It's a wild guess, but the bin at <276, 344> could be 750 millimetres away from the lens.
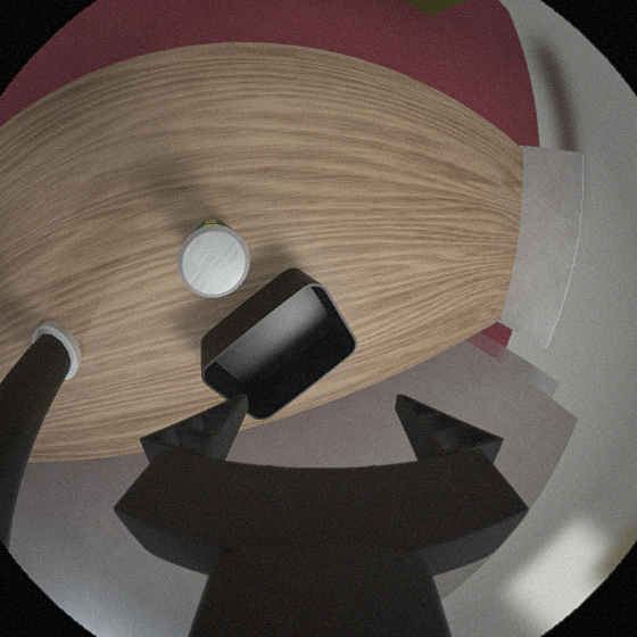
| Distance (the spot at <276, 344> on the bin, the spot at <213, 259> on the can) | 221 millimetres |
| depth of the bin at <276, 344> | 358 millimetres |
